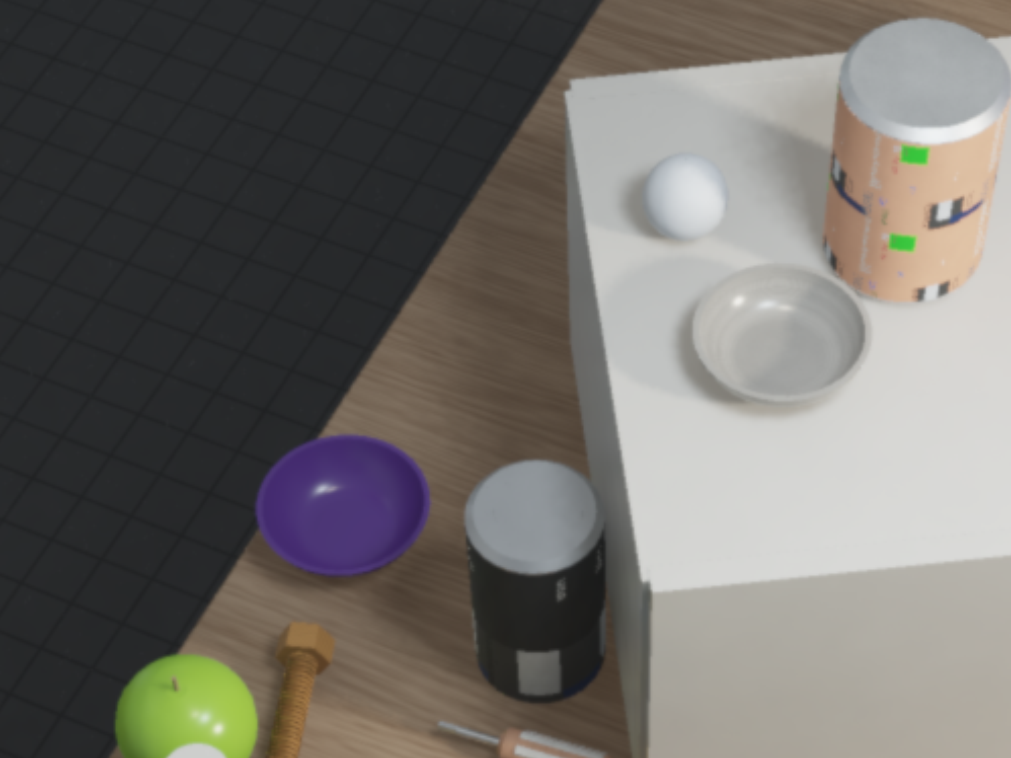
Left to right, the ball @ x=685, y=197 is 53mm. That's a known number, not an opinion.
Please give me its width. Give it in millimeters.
Based on your figure, 53mm.
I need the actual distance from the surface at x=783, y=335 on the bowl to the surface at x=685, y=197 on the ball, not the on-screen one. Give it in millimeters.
It comes to 108mm.
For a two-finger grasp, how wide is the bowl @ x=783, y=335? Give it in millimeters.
110mm wide.
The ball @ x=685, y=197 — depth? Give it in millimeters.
It's 1625mm away.
